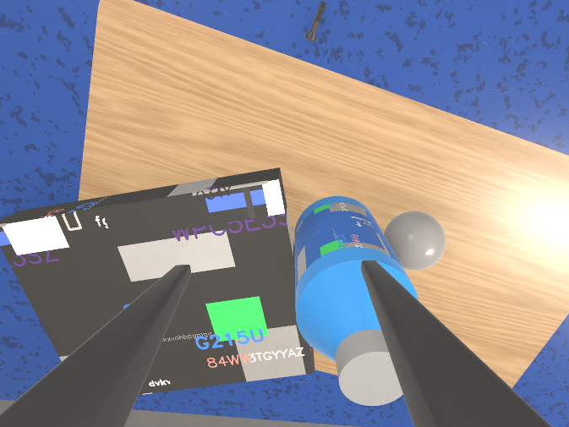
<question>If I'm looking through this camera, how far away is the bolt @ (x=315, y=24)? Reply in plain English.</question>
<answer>The camera is separated from the bolt @ (x=315, y=24) by 21.5 centimetres.</answer>
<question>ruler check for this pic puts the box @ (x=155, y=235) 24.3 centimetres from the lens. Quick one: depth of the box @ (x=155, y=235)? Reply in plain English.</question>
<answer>The box @ (x=155, y=235) sits 24.3 centimetres from the camera.</answer>
